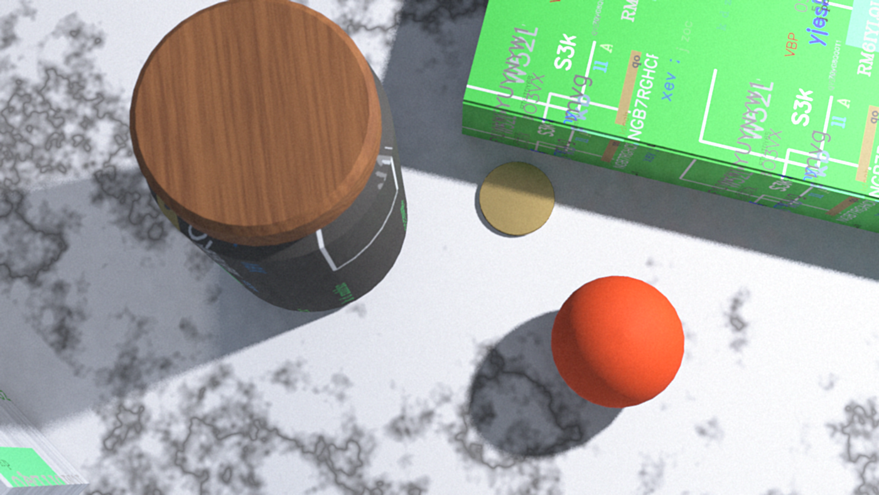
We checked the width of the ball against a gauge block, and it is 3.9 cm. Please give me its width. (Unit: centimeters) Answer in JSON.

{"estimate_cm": 3.9}

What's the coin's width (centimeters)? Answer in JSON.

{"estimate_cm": 2.4}

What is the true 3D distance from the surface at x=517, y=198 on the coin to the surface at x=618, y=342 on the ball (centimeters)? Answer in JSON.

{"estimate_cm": 6.9}

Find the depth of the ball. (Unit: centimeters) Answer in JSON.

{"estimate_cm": 32.5}

